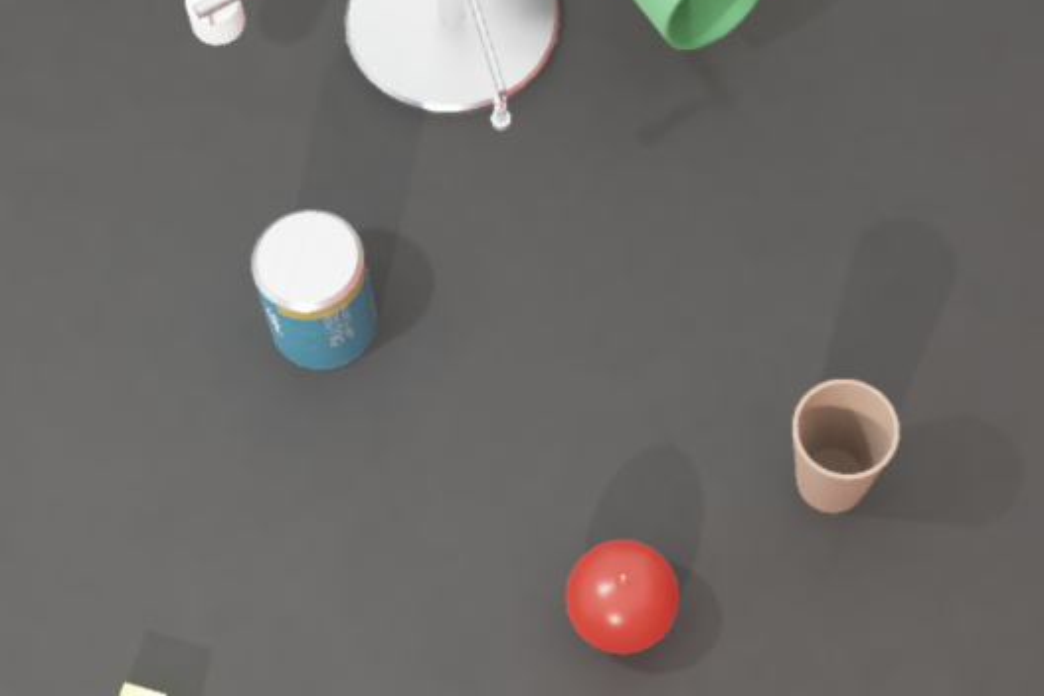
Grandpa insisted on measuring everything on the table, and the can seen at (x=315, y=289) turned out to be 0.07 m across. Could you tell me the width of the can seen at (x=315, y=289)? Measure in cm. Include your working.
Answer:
Actual span ≈ 7.0 cm (your figure)
So the width is 7.0 cm.
